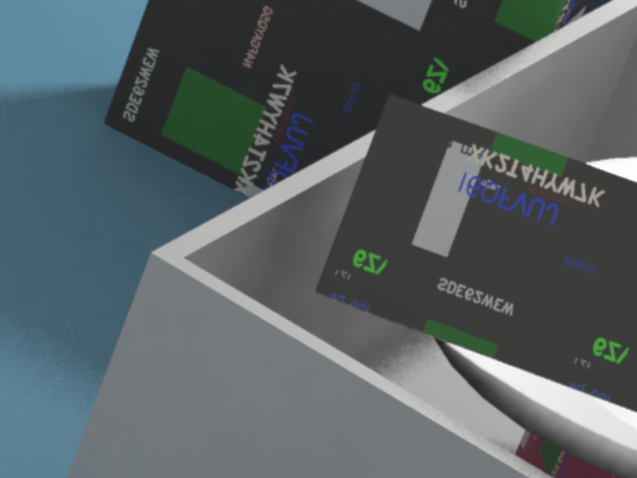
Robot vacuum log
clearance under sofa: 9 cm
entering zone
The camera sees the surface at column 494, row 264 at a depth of 143 cm.
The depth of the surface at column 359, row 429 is 139 cm.
